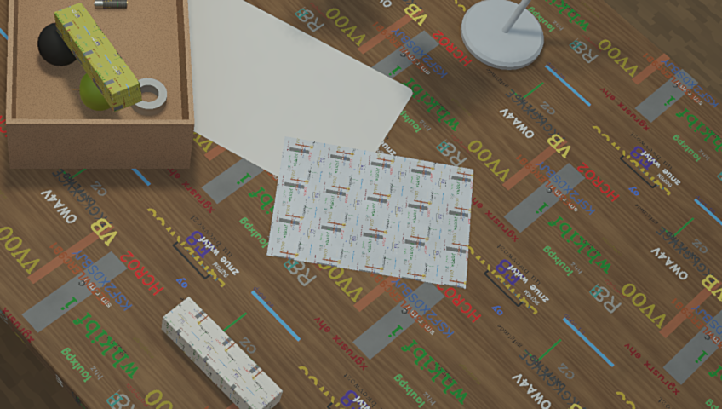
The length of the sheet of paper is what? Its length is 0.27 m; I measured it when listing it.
0.27 m

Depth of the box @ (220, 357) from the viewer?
roughly 1.72 m

